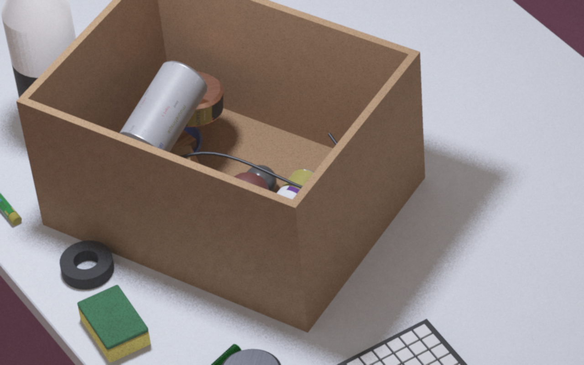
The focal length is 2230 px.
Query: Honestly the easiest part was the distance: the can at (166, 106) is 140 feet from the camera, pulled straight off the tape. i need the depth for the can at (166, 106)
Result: About 9.2 feet, going by the photo. Is 140 feet a typo?
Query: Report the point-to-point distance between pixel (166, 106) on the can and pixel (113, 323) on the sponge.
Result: Around 0.9 feet, point to point.
